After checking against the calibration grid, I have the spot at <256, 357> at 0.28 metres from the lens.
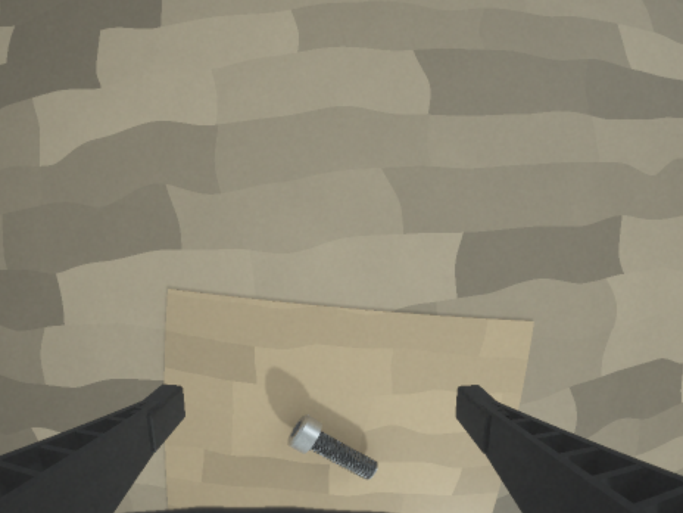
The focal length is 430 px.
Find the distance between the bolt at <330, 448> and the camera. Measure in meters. 0.266 m
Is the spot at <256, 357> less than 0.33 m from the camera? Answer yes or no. yes
